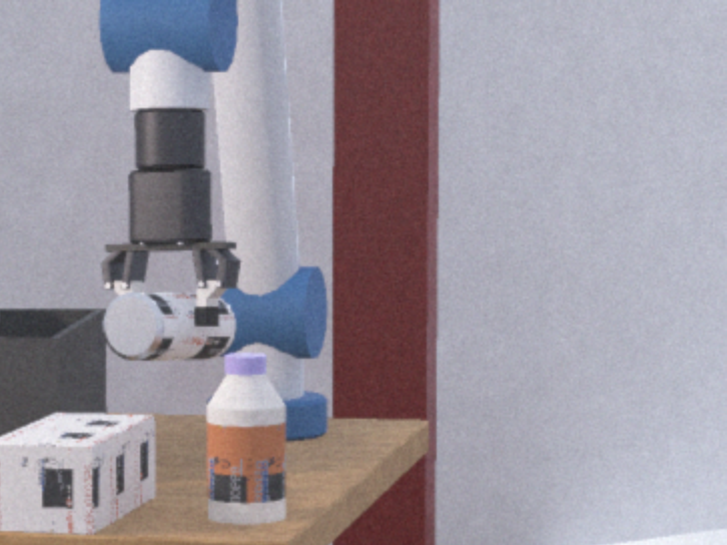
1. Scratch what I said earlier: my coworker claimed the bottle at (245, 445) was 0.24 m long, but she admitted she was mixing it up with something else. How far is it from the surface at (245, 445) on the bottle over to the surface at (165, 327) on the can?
Close to 0.17 m.
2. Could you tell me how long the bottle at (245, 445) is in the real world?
Around 0.12 m long.
